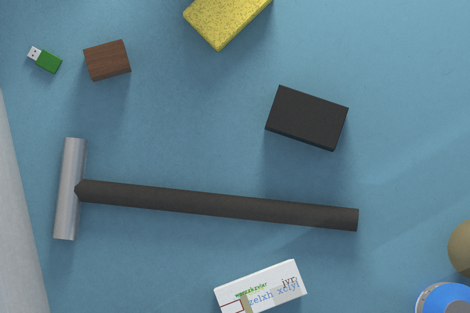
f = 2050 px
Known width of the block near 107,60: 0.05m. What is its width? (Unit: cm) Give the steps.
Physical size = 5.0 cm (your figure)
There's nothing to calculate: the width is 5.0 cm.
